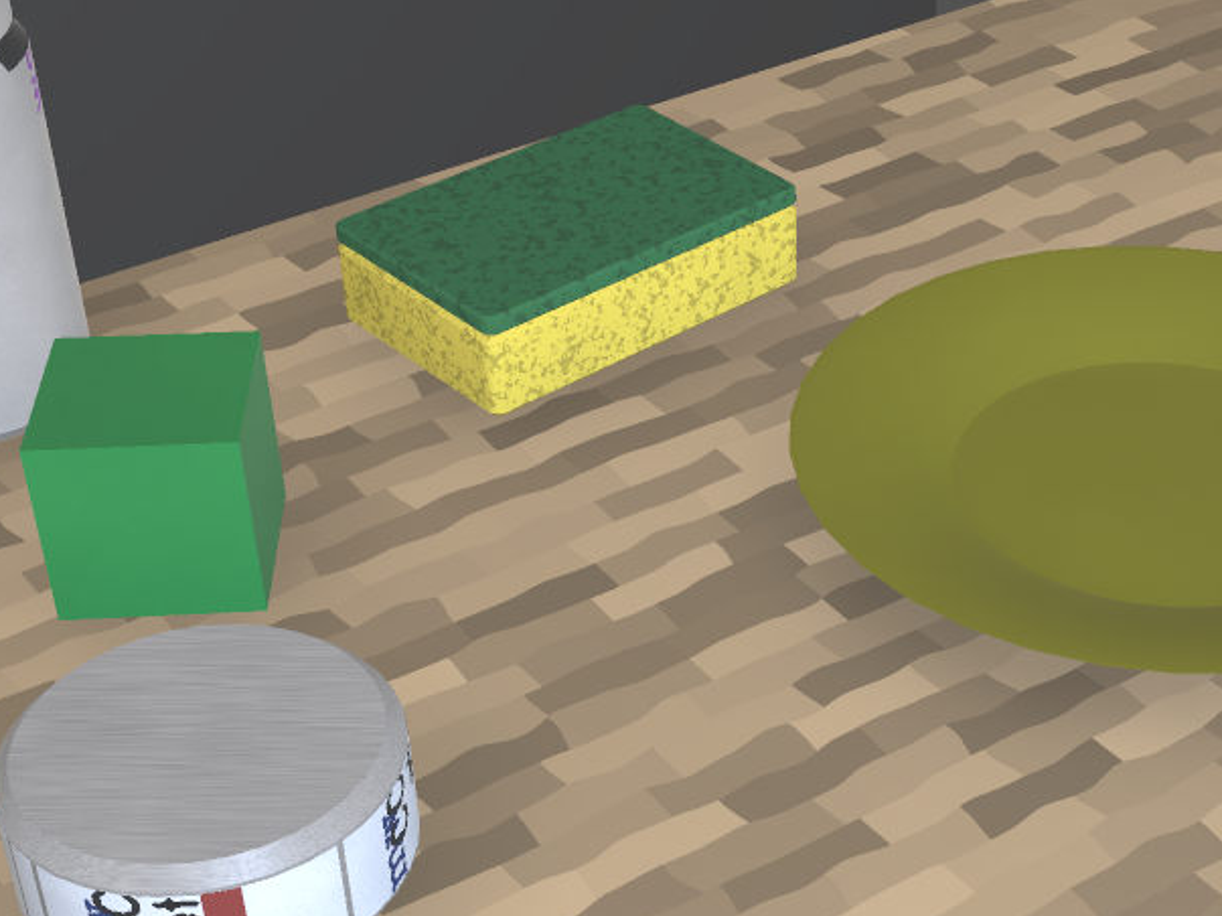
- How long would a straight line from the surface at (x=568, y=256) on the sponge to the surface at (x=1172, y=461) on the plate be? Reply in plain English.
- Close to 17.5 centimeters.
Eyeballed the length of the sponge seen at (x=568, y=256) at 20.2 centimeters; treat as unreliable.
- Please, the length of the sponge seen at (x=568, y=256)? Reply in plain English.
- That's around 12.4 centimeters.
